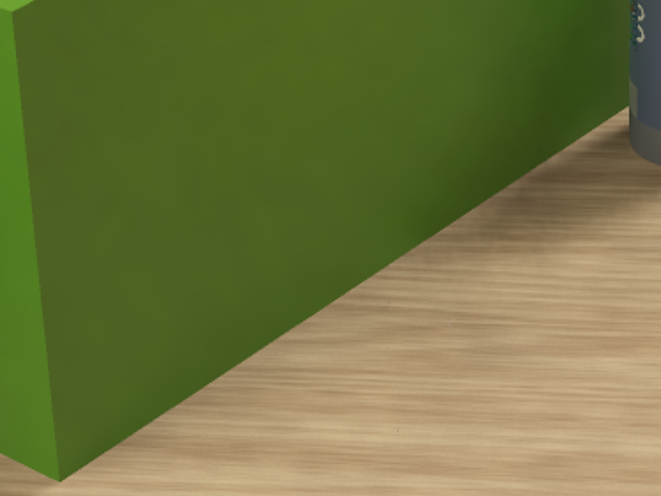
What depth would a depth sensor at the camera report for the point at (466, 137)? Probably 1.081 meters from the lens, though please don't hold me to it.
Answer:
Somewhere near 1.128 meters.
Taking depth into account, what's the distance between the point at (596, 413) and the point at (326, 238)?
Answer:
That's roughly 0.118 meters.
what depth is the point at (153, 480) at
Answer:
Estimated at 1.006 meters.
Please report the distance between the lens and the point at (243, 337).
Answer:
Estimated at 1.061 meters.
